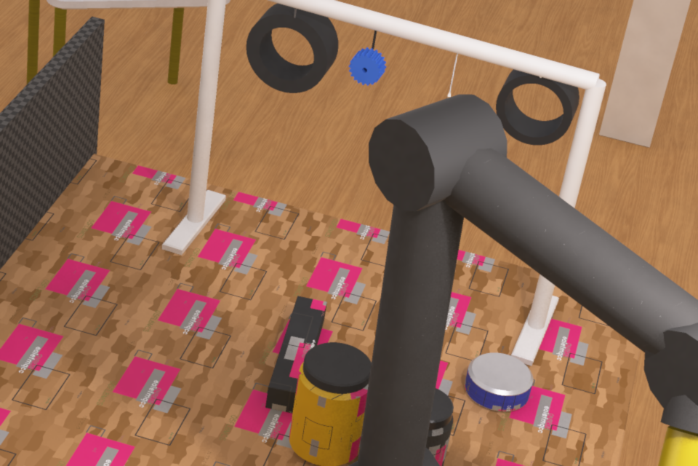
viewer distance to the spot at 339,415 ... 6.3 feet.
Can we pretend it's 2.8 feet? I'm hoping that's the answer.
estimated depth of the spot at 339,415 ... 6.3 feet.
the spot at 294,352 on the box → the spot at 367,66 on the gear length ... 1.2 feet.
